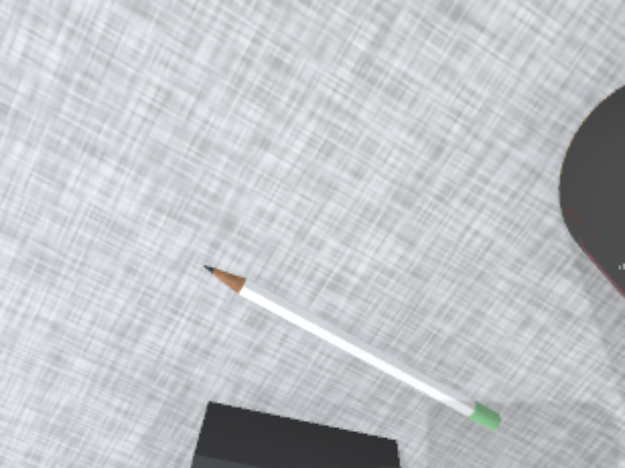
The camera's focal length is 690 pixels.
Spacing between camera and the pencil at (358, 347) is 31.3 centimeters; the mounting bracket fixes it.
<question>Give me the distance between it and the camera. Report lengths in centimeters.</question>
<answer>31.3 centimeters.</answer>
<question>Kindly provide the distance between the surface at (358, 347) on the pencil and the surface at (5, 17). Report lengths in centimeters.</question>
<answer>19.6 centimeters.</answer>
